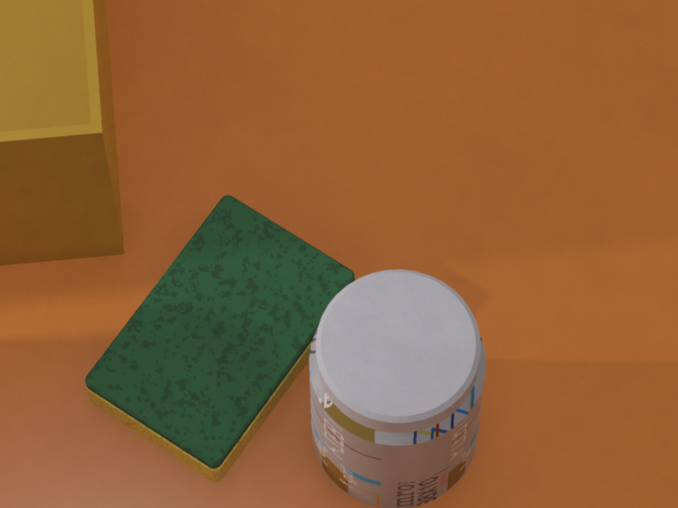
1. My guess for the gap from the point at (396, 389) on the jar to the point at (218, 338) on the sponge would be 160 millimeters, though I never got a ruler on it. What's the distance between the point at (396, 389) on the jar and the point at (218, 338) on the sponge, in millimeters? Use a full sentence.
The 3D distance between the point at (396, 389) on the jar and the point at (218, 338) on the sponge comes to 119 millimeters.
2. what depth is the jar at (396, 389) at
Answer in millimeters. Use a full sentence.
The camera sees the jar at (396, 389) at a depth of 1096 millimeters.
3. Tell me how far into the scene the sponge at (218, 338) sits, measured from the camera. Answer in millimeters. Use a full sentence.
The distance between the lens and the sponge at (218, 338) is 1190 millimeters.
